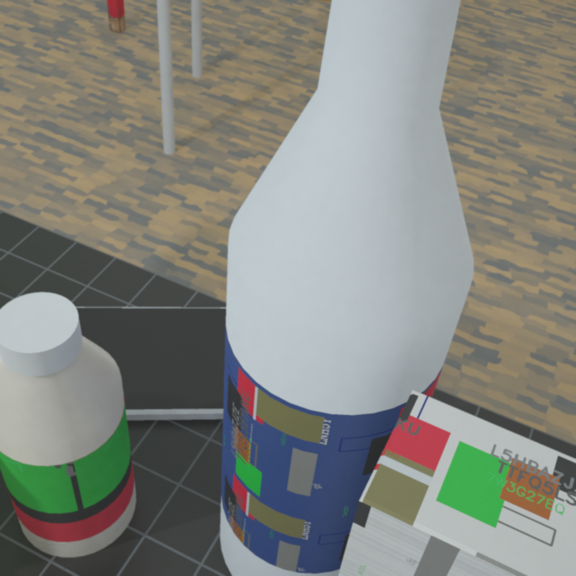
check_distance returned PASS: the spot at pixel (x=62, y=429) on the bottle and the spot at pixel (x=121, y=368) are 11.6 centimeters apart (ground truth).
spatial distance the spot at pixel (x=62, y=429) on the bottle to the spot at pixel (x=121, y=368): 11.6 centimeters.
